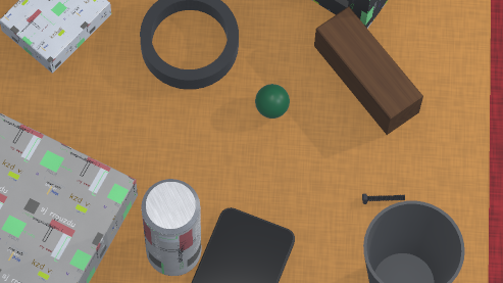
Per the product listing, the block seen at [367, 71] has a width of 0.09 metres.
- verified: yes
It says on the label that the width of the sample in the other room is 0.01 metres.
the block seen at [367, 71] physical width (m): 0.09
